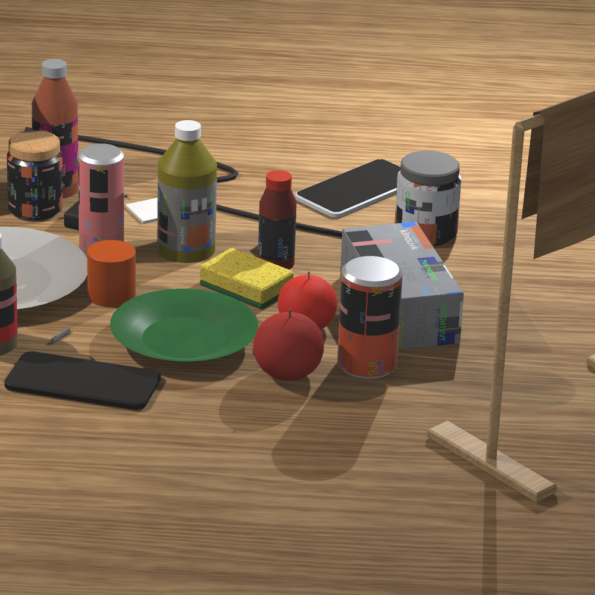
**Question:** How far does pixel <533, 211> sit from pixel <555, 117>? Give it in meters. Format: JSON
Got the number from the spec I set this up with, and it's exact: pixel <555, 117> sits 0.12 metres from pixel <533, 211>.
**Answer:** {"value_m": 0.12}

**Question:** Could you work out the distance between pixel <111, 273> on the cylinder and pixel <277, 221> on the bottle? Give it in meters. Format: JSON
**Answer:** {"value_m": 0.23}

